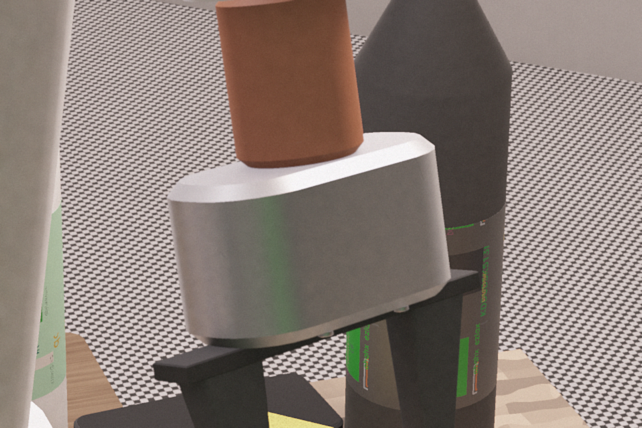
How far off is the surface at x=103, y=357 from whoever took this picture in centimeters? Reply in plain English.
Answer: Approximately 304.1 centimeters.
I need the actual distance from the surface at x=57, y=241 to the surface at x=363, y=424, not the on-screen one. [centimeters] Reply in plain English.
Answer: Close to 20.5 centimeters.
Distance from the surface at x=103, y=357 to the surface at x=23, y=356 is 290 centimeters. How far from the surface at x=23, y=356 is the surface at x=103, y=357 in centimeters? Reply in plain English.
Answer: It's 290 centimeters, as stated.
